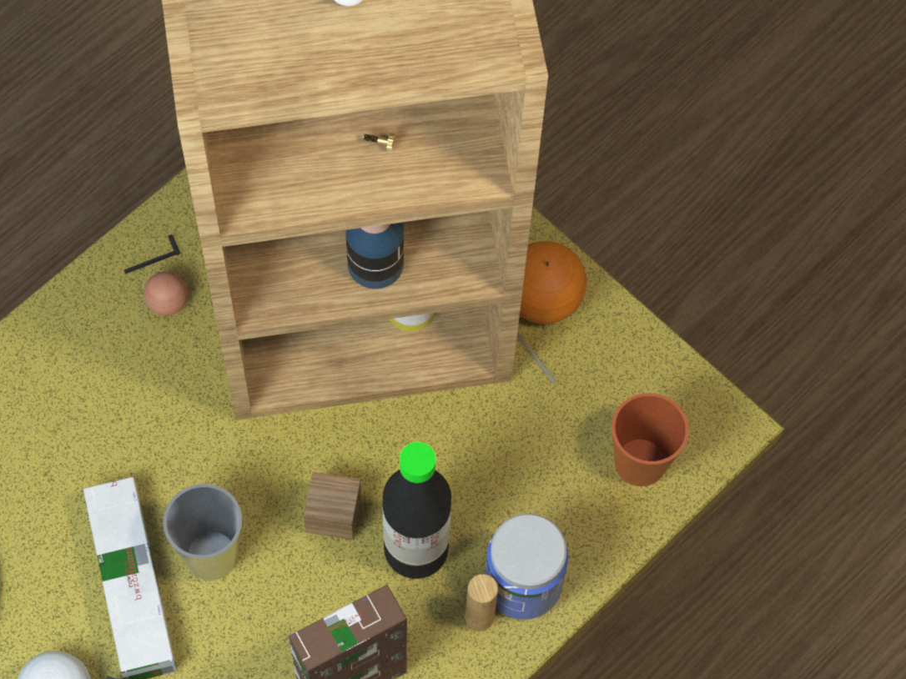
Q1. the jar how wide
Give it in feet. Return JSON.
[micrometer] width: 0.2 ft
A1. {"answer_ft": 0.2}

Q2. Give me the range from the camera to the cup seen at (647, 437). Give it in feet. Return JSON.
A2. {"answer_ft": 5.7}

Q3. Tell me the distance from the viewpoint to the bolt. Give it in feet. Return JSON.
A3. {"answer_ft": 4.8}

